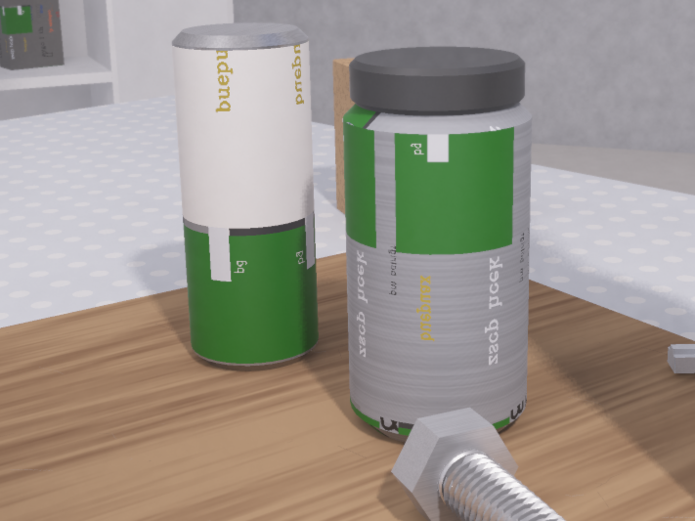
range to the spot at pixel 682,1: 375 cm.
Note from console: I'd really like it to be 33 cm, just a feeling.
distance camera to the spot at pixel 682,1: 375 cm.
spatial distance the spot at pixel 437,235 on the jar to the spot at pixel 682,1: 363 cm.
